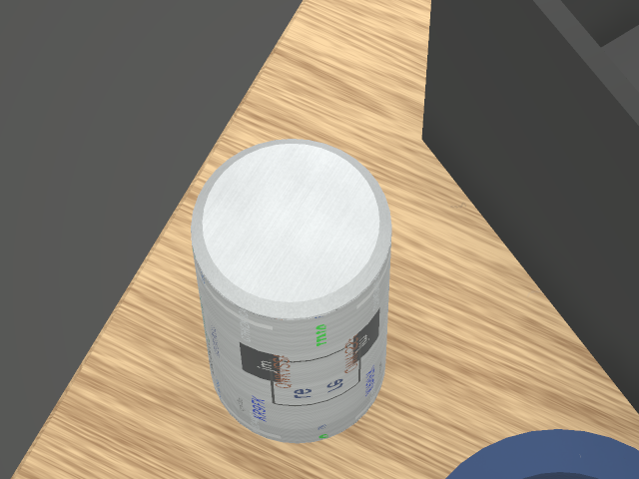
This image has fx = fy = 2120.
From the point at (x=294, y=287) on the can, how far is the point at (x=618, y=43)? 239 millimeters
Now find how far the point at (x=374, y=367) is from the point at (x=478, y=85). 108 millimeters
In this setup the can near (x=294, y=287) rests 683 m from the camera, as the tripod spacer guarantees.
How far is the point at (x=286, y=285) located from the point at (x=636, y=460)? 159 millimeters
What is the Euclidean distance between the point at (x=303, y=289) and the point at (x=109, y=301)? 984 millimeters
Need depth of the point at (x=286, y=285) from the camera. 683 millimeters
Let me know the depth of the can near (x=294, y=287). Roughly 683 millimeters. The 683 m figure must have the wrong number or unit.
